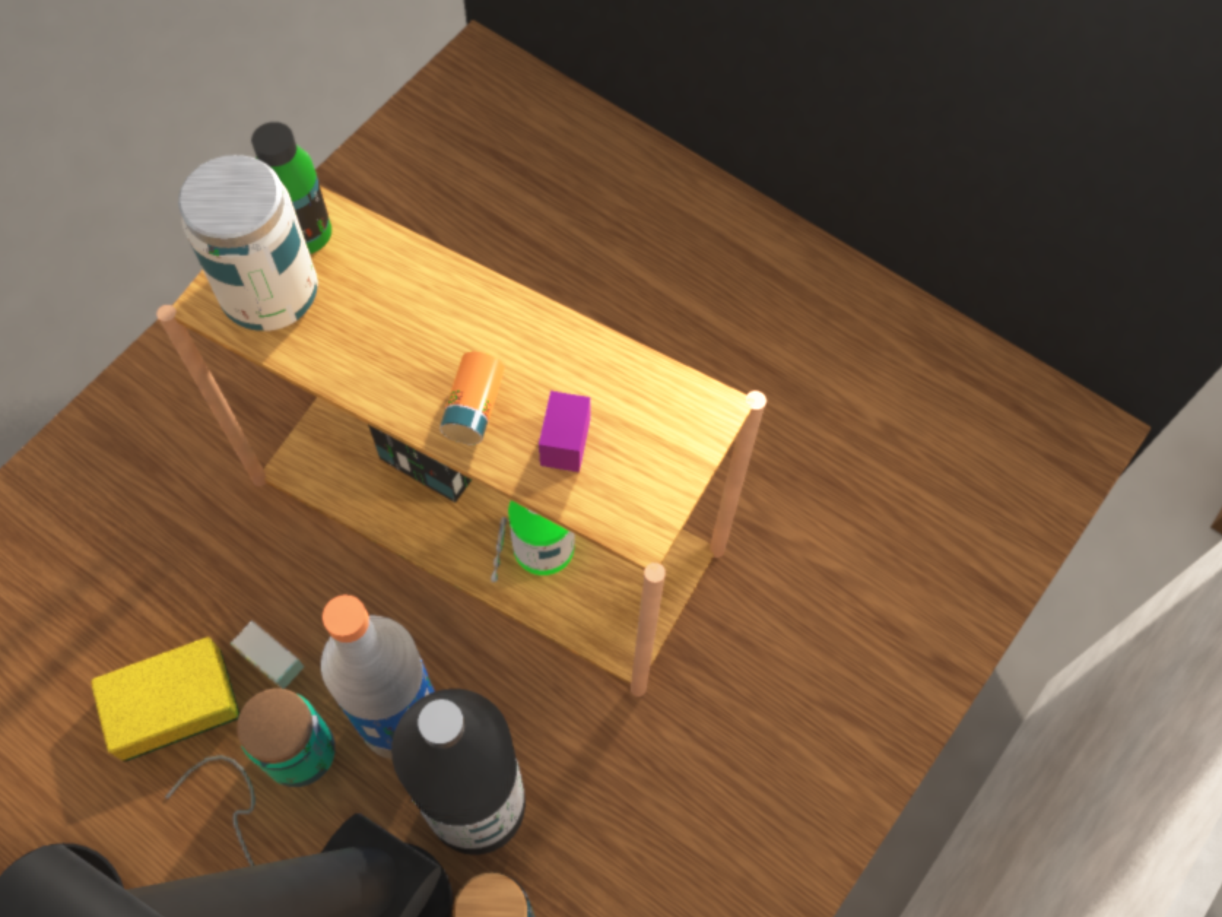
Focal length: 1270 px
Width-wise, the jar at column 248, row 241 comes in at 7.6 centimetres.
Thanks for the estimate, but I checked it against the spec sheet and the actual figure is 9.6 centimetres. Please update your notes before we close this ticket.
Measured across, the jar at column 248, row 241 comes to 9.6 centimetres.
